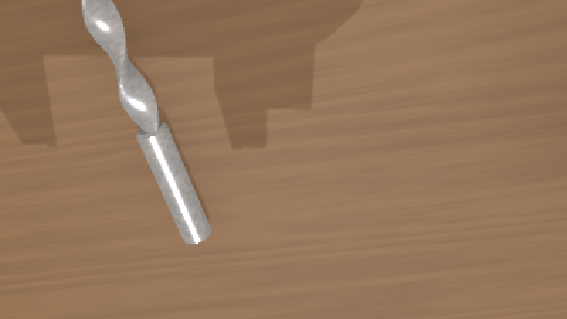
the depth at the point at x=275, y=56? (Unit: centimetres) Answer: Around 13.3 centimetres.
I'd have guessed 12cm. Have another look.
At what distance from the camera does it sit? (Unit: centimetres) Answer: Around 13.3 centimetres.
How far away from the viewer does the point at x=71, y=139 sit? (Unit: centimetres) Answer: Around 14 centimetres.
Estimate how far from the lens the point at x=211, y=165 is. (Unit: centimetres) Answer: Around 14.5 centimetres.
